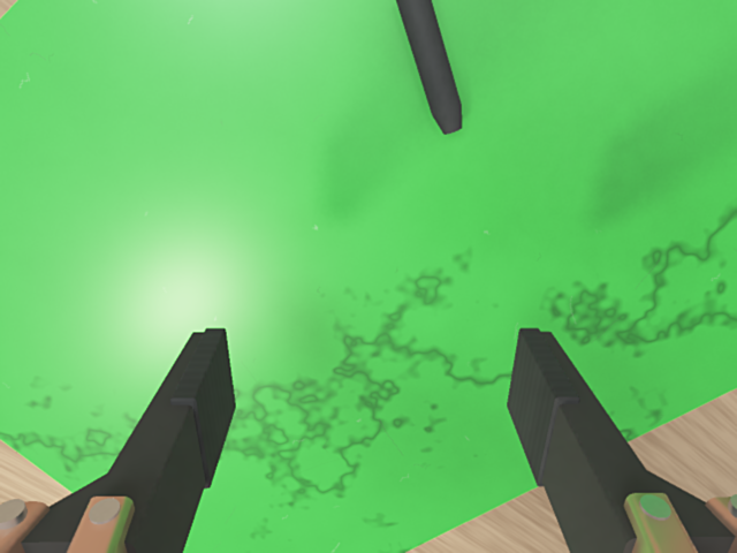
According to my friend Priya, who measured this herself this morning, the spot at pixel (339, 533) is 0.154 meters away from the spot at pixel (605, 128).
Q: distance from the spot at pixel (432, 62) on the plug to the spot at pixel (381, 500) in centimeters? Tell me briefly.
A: It comes to 13.8 centimeters.
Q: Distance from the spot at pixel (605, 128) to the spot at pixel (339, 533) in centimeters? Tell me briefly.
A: 15.4 centimeters, as you mentioned.
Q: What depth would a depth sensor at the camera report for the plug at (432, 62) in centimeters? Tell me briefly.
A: That's 11.2 centimeters.
